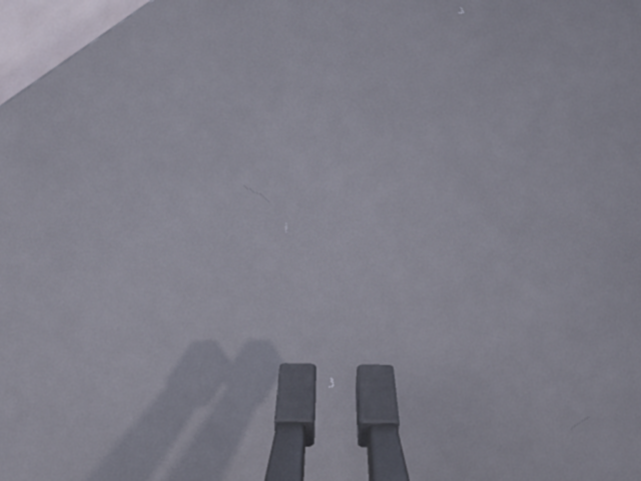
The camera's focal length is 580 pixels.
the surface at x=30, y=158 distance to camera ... 180 millimeters
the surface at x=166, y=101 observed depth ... 199 millimeters
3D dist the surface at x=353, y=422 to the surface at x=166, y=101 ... 124 millimeters
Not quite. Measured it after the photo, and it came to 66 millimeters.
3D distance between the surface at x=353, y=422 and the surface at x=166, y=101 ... 66 millimeters
